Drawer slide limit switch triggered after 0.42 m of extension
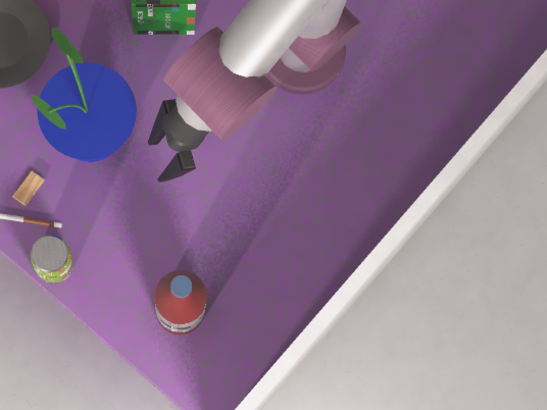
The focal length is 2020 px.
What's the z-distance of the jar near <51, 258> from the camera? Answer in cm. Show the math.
Real span: about 5.9 cm
Endpoints: (34, 267), (69, 250)
Apparent span = sqrt((69 - 34)^2 + (267 - 250)^2) = 39 px
Depth = focal length * real span / apparent span = 2020 * 5.9 / 39 = 305.6 cm
